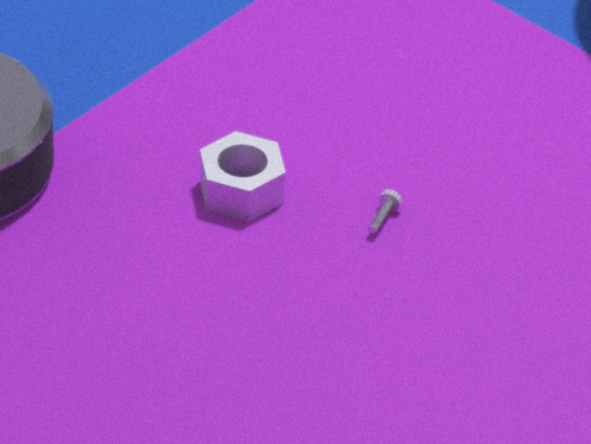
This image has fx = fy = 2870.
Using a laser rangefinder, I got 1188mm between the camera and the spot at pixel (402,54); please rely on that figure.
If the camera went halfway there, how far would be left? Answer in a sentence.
It works out to 594mm.
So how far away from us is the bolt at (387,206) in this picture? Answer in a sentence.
The z-distance from the camera to the bolt at (387,206) is 1109mm.
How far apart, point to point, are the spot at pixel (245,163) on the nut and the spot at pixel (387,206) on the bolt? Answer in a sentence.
In the real scene, the spot at pixel (245,163) on the nut and the spot at pixel (387,206) on the bolt are separated by 59mm, point to point.
